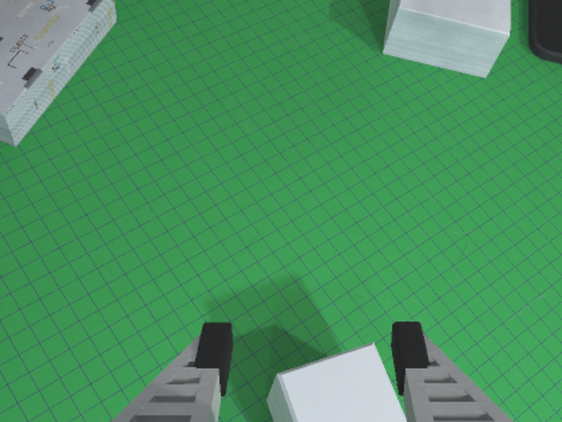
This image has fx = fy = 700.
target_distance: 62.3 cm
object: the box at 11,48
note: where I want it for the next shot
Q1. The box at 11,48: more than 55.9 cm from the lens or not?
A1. No

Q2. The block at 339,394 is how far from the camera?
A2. About 25.6 cm

